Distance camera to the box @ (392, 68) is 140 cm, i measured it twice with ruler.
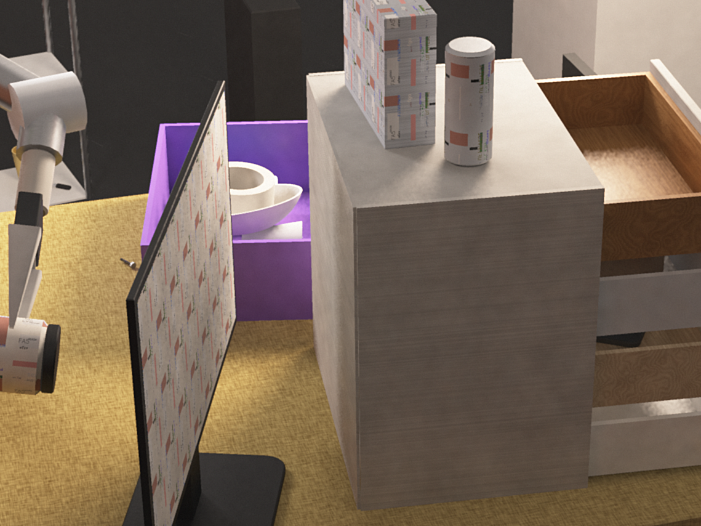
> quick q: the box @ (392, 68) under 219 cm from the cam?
Yes.
